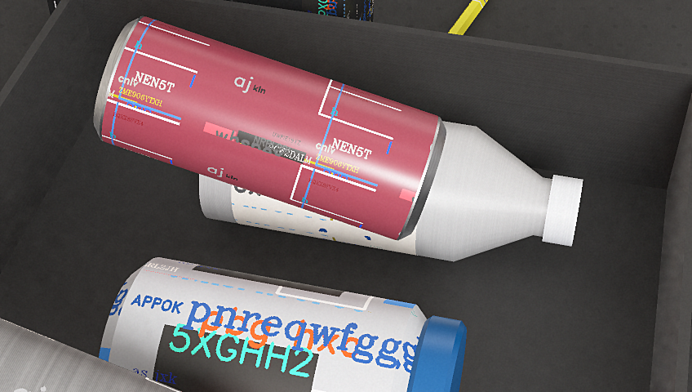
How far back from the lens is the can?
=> Looks like 47.8 cm.
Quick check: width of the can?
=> Approximately 5.2 cm.
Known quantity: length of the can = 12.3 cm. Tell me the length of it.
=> 12.3 cm end to end.
